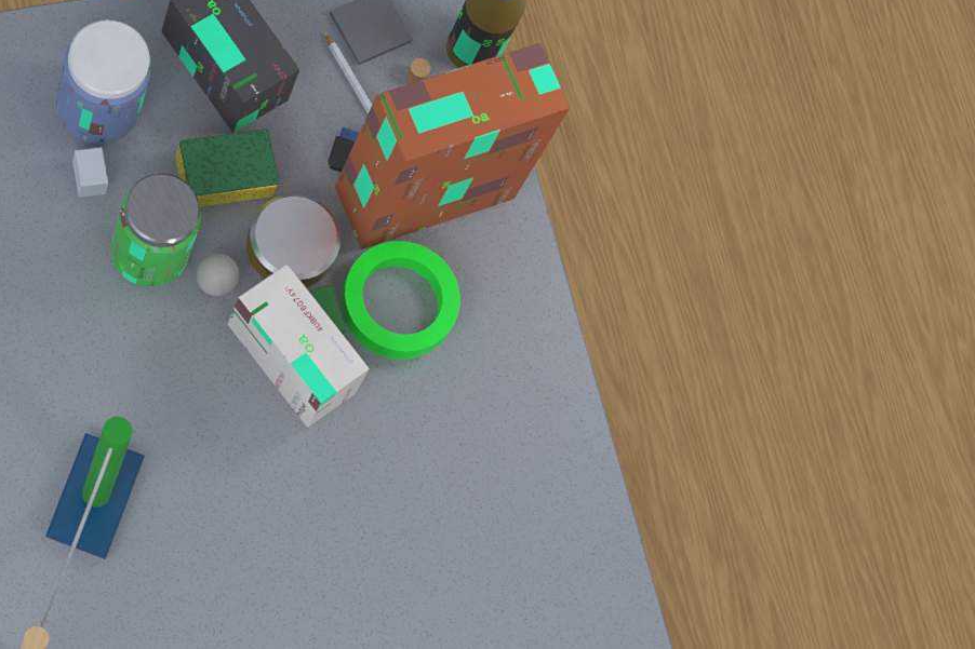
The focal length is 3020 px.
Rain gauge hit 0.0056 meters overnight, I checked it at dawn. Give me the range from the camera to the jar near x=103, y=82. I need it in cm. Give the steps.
Real span ≈ 7.9 cm
Opposite edges: (61, 73), (145, 90)
Span in pixels = √((145 - 61)² + (90 - 73)²) = 86 px
Depth = focal length · real span / span in pixels = 3020 · 7.9 / 86 = 277.4 cm
